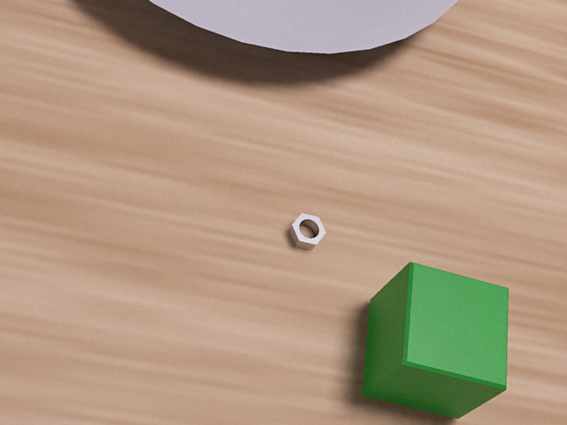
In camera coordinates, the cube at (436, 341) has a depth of 30 cm.
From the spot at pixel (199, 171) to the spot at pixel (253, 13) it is 6 cm.
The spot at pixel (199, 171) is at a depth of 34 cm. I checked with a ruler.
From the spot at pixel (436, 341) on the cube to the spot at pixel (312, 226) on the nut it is 6 cm.
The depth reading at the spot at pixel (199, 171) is 34 cm.
